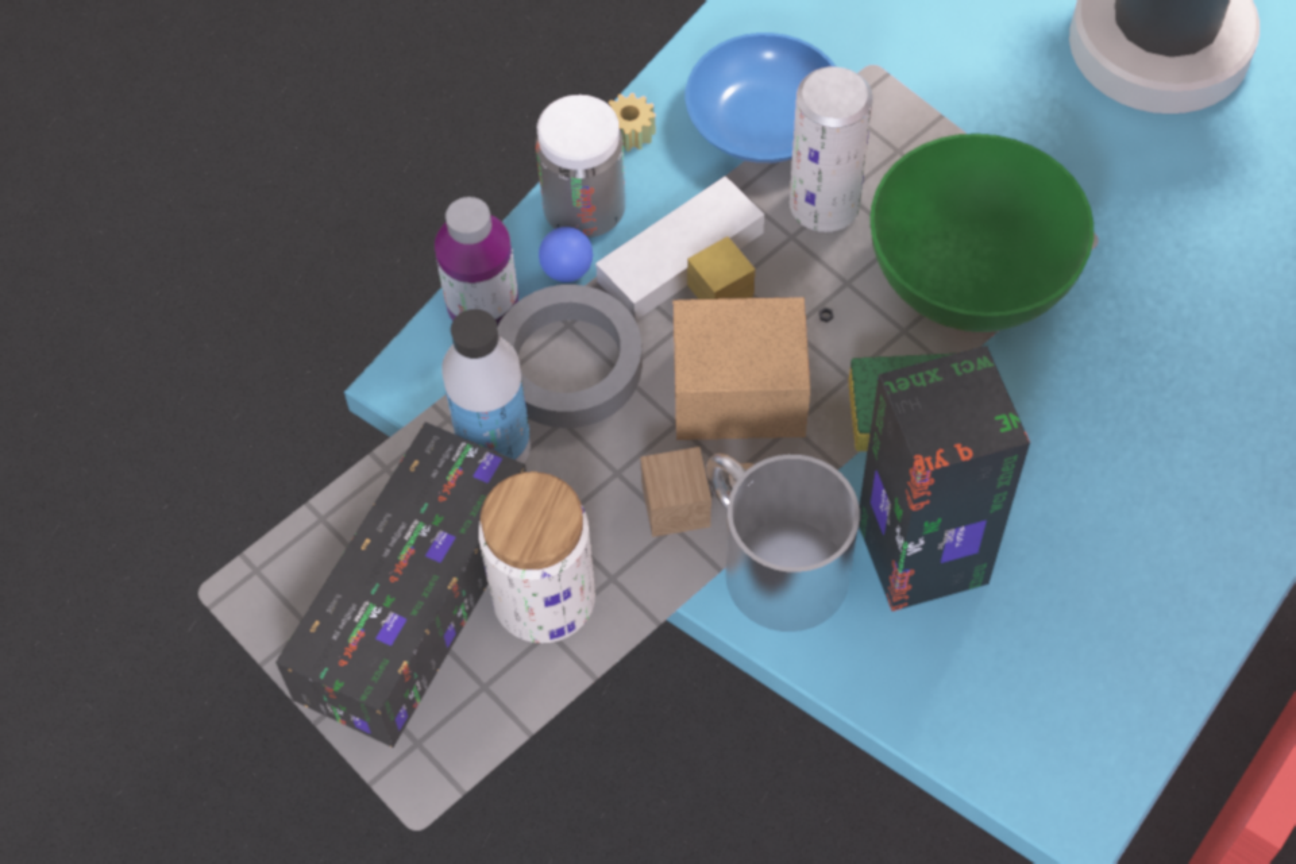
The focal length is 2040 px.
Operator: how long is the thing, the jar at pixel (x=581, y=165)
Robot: 0.1 m
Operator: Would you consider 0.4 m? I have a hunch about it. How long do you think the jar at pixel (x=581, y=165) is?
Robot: 0.1 m
